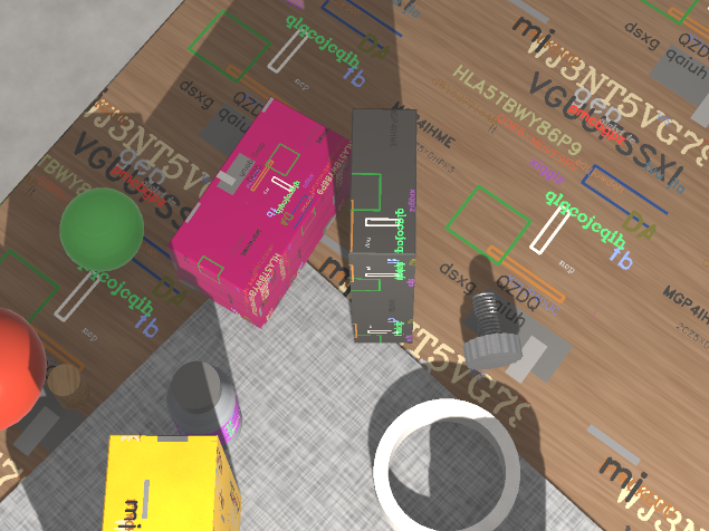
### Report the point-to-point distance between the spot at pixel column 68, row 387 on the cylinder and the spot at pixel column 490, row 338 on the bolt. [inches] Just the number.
10.9

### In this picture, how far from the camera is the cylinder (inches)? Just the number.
44.2

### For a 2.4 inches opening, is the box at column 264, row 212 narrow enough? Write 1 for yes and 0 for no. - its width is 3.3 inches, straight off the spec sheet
0

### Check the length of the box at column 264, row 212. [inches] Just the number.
5.4

